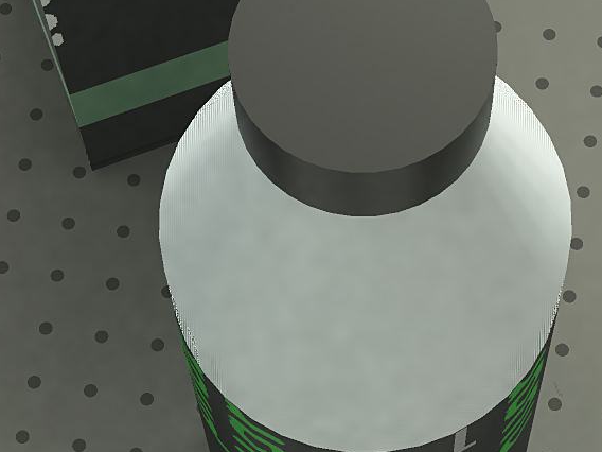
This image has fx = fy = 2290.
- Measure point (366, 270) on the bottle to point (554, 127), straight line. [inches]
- 6.6 in
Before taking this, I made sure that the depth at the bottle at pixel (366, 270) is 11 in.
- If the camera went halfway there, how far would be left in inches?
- 5.5 in
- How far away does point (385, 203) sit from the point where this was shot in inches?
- 10.4 in
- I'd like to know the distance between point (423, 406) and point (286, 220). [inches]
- 1.5 in
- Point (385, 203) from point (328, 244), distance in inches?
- 0.6 in
